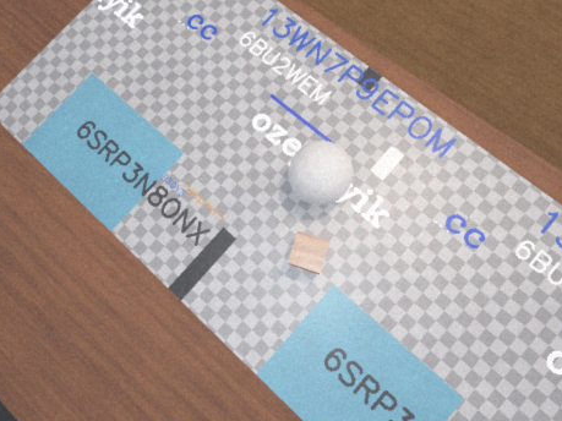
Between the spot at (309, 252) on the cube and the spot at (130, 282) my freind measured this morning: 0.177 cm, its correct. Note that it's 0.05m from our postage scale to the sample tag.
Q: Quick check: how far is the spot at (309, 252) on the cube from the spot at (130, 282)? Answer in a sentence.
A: I think there's been a mix-up: it looks like 0.177m, not 0.177 cm.
